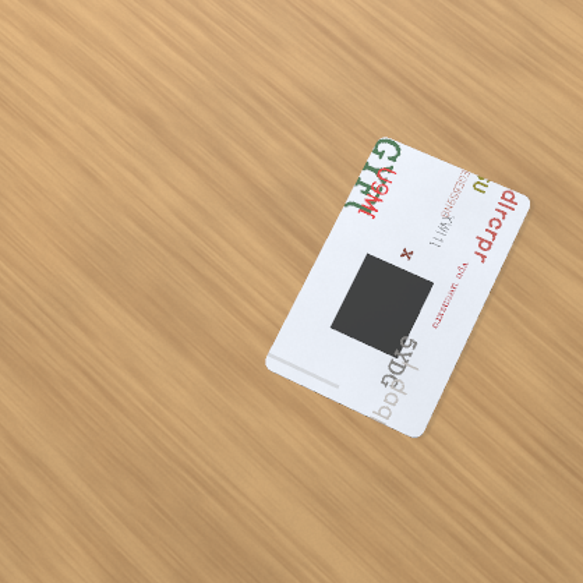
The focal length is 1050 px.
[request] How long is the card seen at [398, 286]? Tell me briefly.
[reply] I make the card seen at [398, 286] about 8.6 centimetres.
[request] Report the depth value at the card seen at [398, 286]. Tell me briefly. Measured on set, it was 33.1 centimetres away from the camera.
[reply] It's 33.1 centimetres away.
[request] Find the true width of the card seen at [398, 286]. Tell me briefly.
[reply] 5.4 centimetres
